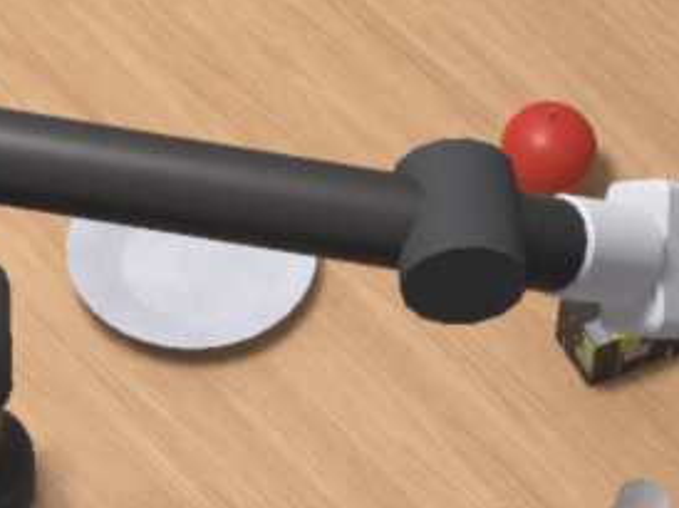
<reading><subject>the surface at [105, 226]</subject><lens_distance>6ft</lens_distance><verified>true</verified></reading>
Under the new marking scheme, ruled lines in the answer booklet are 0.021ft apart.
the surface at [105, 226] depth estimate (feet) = 6
